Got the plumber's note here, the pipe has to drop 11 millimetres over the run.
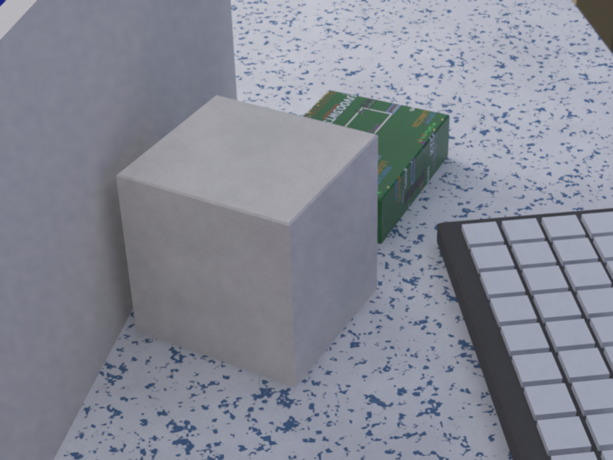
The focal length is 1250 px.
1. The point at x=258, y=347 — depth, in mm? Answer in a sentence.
The camera is 513 millimetres from the point at x=258, y=347.
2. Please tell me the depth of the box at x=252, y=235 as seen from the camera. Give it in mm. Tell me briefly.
Approximately 482 millimetres.
